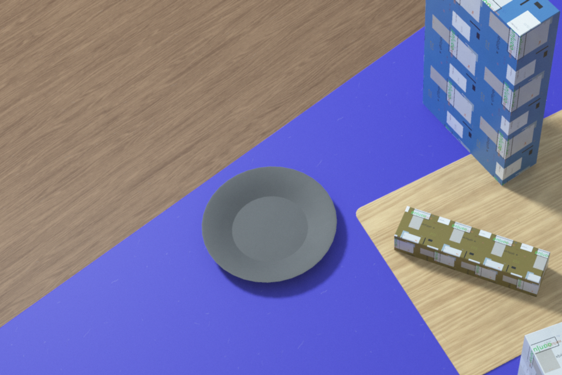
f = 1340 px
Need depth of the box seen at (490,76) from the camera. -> ~165 centimeters.
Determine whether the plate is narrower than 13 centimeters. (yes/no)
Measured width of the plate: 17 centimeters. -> No.
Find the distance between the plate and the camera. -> ~172 centimeters.
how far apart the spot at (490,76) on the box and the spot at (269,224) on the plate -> ~34 centimeters.
